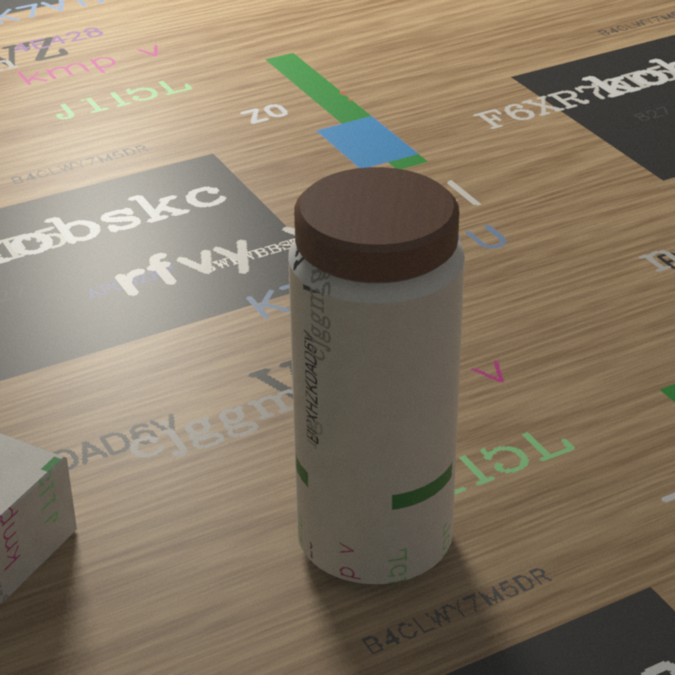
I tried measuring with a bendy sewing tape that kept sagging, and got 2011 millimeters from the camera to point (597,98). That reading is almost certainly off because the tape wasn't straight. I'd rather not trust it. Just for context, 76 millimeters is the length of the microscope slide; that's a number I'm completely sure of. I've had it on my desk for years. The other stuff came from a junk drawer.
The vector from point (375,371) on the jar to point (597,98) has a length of 452 millimeters.
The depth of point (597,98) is 925 millimeters.
